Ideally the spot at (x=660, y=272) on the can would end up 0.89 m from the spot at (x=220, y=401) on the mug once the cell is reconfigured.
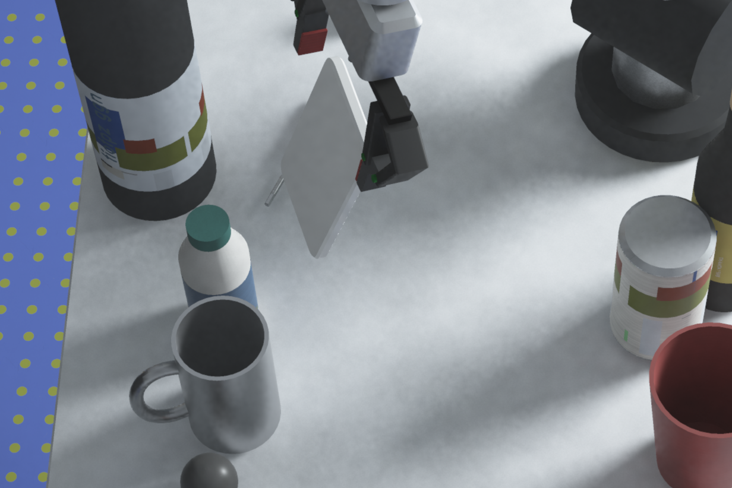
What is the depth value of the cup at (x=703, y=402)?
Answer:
The cup at (x=703, y=402) sits 1.5 m from the camera.
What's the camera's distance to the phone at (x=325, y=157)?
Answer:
The phone at (x=325, y=157) is at a depth of 1.25 m.
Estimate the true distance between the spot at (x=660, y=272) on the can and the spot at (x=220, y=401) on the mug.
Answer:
Measured point to point, the spot at (x=660, y=272) on the can and the spot at (x=220, y=401) on the mug are 0.31 m apart.
